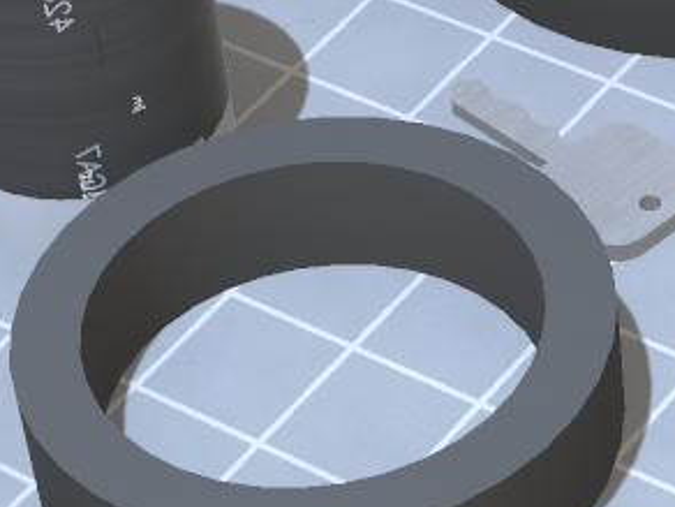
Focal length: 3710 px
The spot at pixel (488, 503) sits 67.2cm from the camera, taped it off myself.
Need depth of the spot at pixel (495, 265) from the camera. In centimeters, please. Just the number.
73.6
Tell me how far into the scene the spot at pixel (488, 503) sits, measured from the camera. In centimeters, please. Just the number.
67.2
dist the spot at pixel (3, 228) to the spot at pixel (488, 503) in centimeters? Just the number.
14.5
